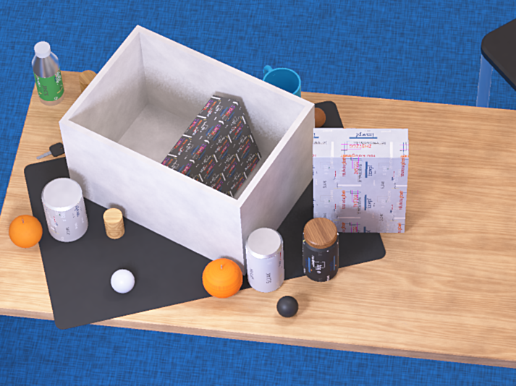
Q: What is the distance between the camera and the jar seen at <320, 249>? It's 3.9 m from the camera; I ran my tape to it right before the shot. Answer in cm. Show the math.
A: Depth ≈ 390.0 cm (from the question)
There's nothing to calculate: the depth is 390.0 cm.
